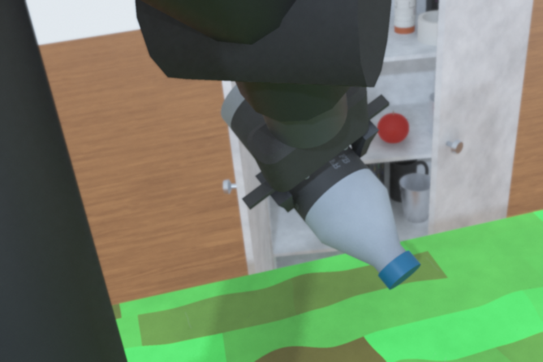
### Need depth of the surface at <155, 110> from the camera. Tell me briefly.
Depth: 2992 mm.

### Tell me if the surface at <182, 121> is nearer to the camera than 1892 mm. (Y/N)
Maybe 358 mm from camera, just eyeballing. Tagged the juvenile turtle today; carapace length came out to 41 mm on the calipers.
N

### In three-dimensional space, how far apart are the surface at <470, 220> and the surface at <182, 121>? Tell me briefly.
1710 mm or so.

